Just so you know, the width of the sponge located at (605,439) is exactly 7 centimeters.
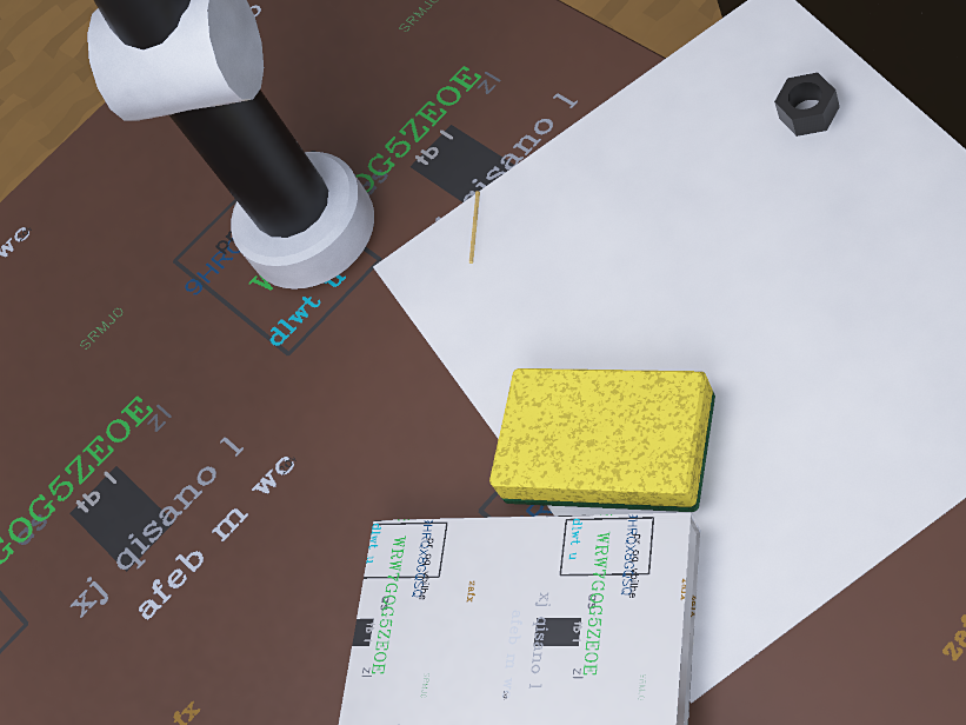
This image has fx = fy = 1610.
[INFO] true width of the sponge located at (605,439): 7 centimeters.
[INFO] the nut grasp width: 3 centimeters.
